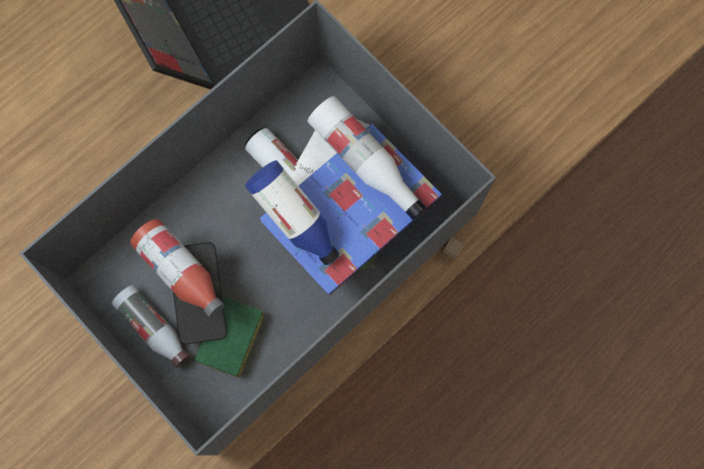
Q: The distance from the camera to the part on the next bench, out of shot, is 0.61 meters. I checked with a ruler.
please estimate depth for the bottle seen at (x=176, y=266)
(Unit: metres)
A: 1.5
